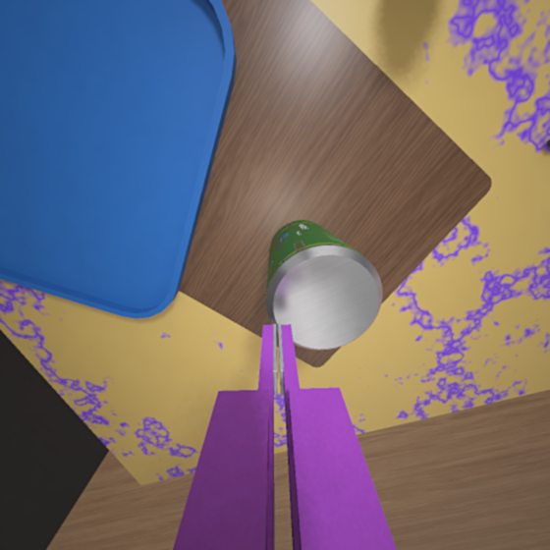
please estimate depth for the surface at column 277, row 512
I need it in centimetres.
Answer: 168.4 cm.
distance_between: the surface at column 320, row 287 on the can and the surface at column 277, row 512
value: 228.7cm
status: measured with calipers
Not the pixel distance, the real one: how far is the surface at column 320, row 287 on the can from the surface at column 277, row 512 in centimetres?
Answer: 228.7 cm.
